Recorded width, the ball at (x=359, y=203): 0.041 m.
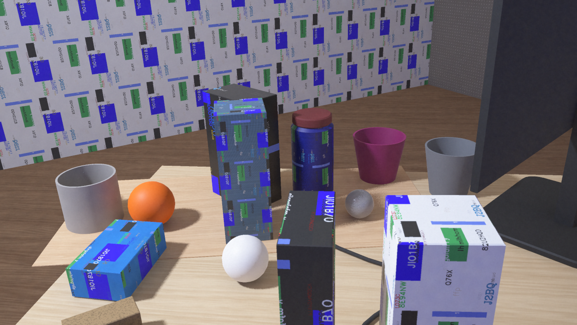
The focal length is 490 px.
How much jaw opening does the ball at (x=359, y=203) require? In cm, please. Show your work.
True size = 4.1 cm (your figure)
Answer: 4.1 cm
